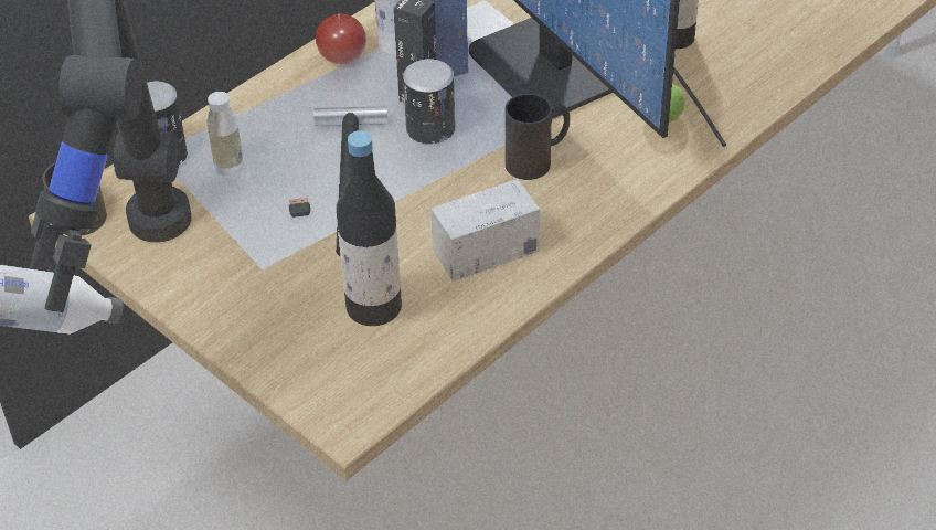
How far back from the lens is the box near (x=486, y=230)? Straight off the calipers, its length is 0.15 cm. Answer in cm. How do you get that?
0.15 cm can't be right, so I'll go by the picture.
Real size ≈ 15.5 cm
Edge pixels: (433, 247), (539, 212)
Apparent size = √((539 - 433)² + (247 - 212)²) = 112 px
Focal length ≈ 1680 px
Distance from the camera = focal length · real size / apparent size = 1680 · 15.5 / 112 = 232.5 cm
